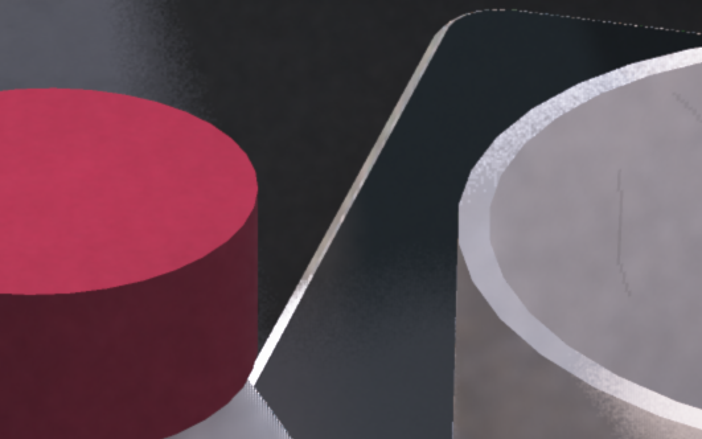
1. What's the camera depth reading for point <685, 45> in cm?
about 62.5 cm
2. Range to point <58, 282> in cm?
about 30.1 cm
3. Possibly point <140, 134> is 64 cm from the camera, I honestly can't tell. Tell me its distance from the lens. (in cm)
about 31.9 cm
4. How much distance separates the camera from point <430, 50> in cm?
about 62.4 cm
